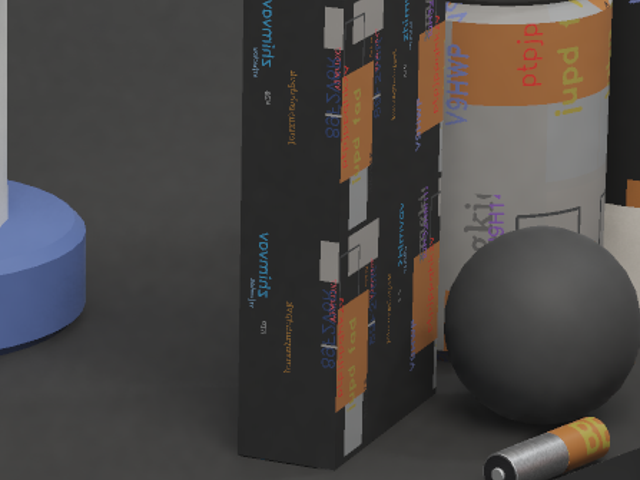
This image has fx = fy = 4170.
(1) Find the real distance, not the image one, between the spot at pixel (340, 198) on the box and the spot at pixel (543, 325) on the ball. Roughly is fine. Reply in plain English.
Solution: approx 9 cm
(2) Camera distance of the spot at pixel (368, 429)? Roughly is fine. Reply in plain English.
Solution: I'd say 138 cm.
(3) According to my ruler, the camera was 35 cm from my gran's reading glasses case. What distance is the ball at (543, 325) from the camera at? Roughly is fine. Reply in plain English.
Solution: Roughly 137 cm.
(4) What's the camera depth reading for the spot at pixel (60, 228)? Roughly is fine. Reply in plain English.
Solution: Approximately 150 cm.
